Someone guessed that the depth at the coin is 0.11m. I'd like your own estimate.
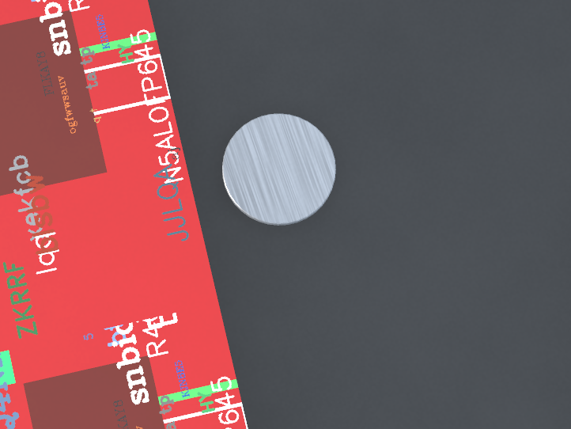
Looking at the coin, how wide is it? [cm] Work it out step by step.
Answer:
Depth ≈ 51.4 cm
Edge pixels: (222, 169), (335, 169)
Apparent size = 335 − 222 = 113 px
Focal length ≈ 2270 px
True size = depth × apparent size / focal length = 51.4 × 113 / 2270 = 2.6 cm
